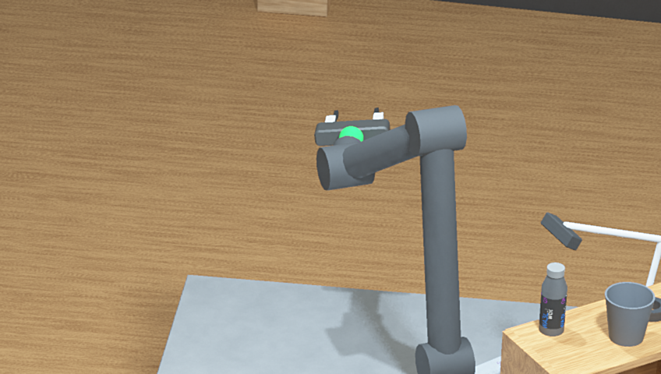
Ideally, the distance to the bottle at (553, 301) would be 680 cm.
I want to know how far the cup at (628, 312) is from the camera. Depth: 475 cm.
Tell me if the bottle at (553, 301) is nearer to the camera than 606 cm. Yep
